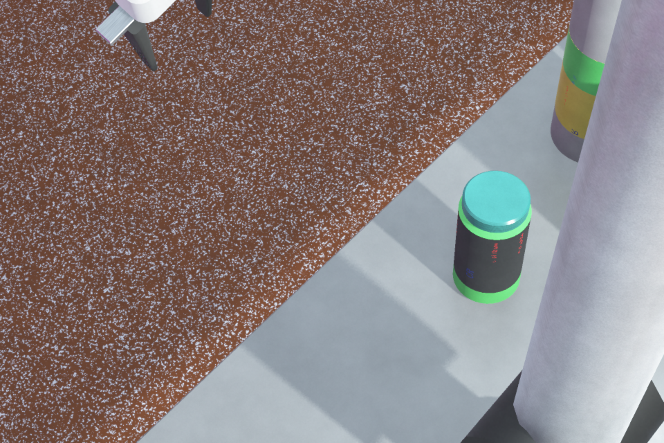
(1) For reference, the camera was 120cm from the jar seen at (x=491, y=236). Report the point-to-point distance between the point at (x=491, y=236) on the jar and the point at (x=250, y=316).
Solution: 145.6cm
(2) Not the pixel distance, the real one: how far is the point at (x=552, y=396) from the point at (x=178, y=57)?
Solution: 232.1cm
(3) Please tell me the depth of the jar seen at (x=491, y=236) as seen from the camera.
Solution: 120cm
